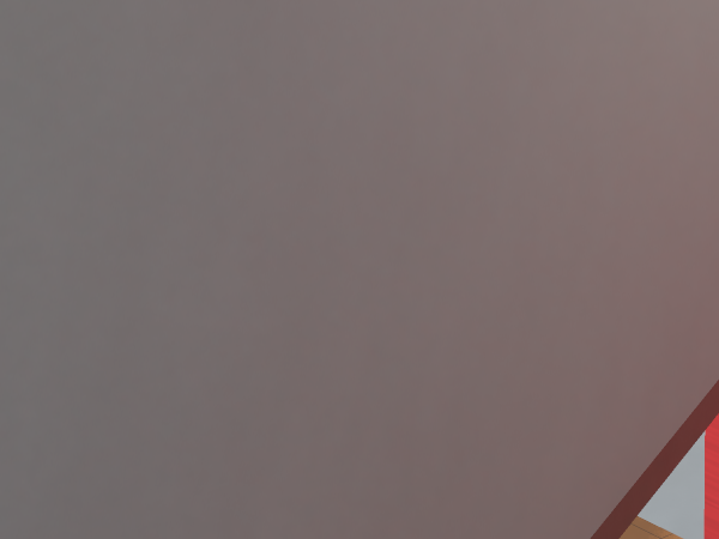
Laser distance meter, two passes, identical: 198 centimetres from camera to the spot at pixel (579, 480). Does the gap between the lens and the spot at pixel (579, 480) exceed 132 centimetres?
Yes
